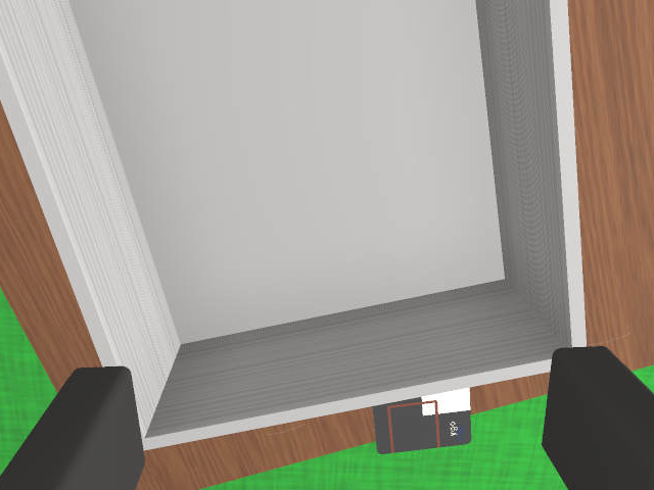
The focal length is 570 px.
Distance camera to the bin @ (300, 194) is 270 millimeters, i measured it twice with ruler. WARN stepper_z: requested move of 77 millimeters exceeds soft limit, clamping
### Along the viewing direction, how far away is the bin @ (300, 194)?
270 millimeters

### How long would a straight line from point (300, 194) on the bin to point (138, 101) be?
84 millimeters

